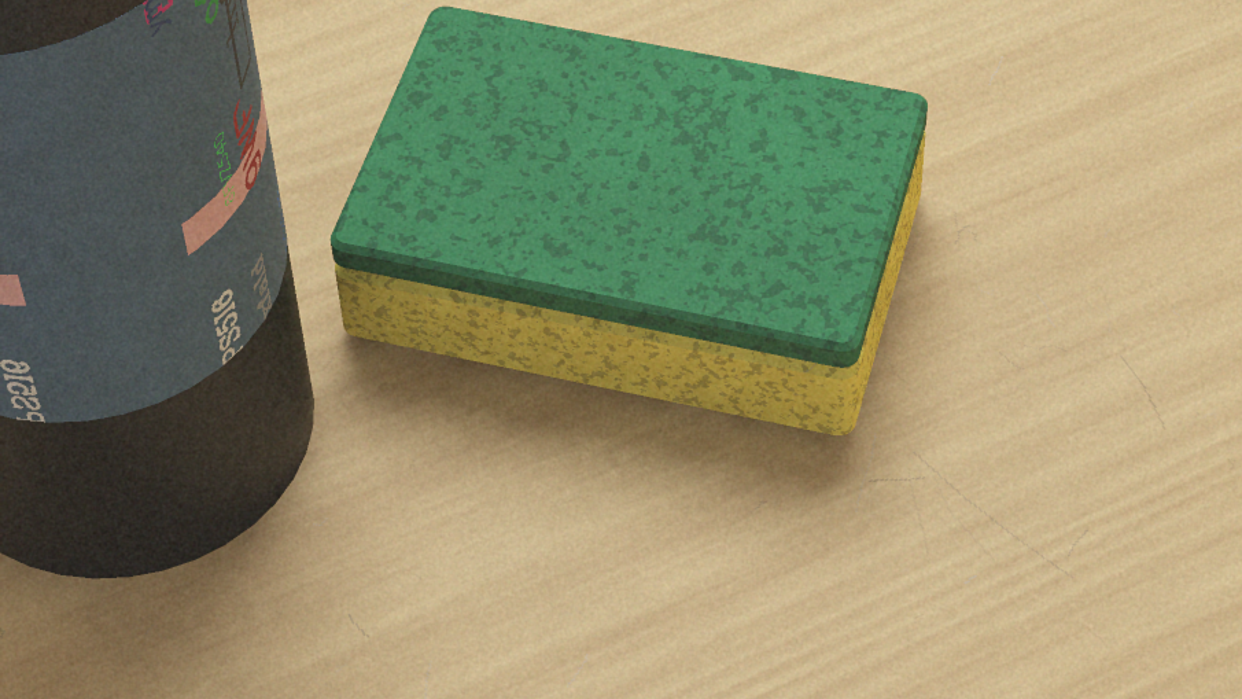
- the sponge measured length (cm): 8.7
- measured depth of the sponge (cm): 47.5
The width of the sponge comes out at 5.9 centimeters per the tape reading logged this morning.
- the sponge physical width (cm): 5.9
